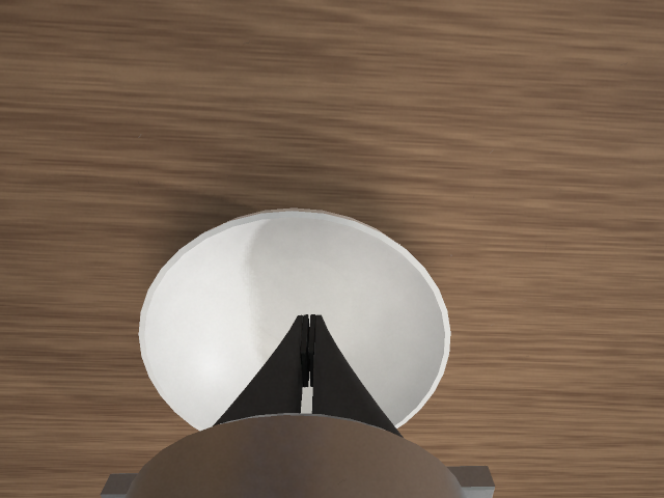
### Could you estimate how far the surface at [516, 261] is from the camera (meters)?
0.26 m.

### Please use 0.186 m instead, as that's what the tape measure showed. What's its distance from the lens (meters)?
0.186 m.

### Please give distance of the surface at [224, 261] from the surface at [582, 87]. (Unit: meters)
0.154 m.

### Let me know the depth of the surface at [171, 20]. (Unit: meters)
0.14 m.

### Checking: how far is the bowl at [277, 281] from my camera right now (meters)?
0.184 m.

